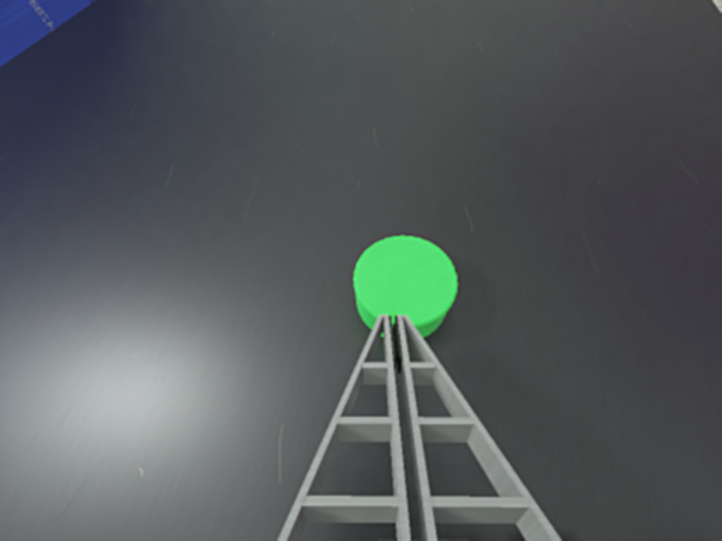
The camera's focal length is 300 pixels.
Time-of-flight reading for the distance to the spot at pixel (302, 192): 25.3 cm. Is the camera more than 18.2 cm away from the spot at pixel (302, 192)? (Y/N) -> Y
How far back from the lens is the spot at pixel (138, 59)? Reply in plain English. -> The depth is 37.1 cm.
